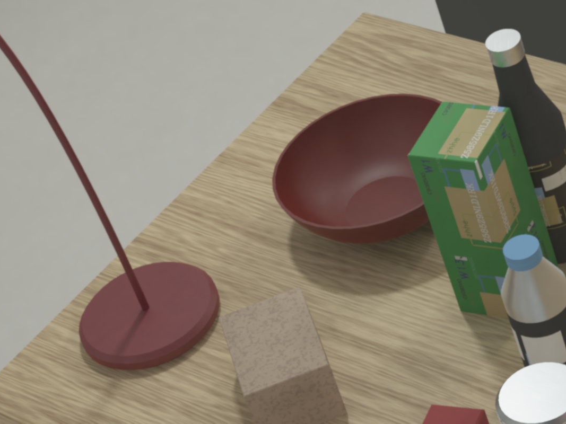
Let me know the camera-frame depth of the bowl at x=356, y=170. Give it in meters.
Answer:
2.56 m.
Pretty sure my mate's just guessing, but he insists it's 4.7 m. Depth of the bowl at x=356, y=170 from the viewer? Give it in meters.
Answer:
2.56 m.
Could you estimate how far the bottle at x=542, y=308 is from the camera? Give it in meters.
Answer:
2.21 m.
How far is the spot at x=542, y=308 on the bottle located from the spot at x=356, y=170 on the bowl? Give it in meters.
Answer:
0.4 m.
